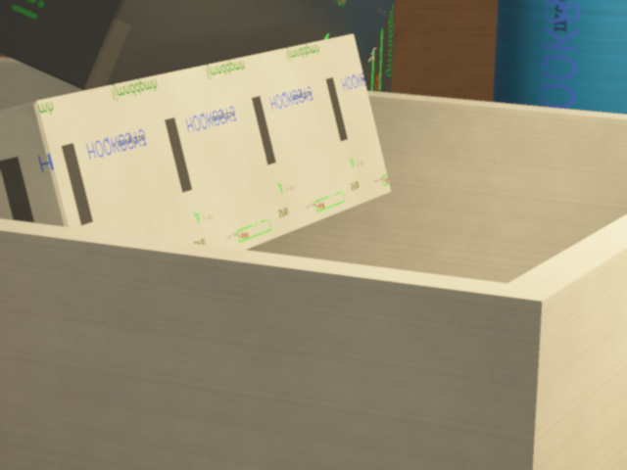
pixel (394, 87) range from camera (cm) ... 453.6
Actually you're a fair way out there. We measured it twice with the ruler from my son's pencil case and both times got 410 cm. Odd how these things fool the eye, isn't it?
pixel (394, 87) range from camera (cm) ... 410
